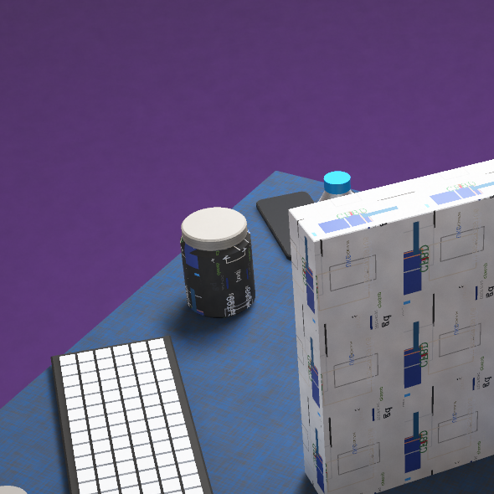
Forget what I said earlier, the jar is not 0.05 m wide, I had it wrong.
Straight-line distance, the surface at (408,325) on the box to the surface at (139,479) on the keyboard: 0.31 m.
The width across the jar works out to 0.077 m.
